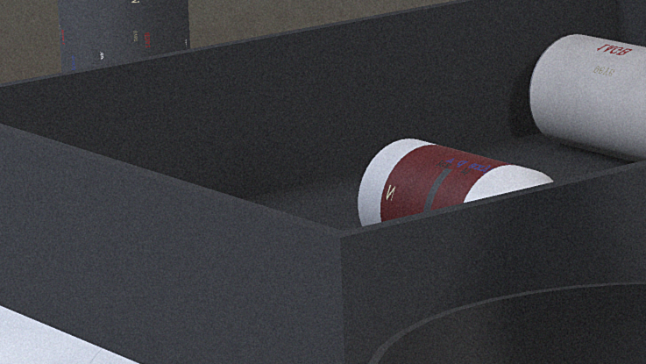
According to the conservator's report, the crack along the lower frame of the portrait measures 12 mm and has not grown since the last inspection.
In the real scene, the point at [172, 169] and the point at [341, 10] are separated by 3490 mm, point to point.
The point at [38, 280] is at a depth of 1106 mm.
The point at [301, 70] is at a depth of 1284 mm.
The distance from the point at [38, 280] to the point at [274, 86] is 210 mm.
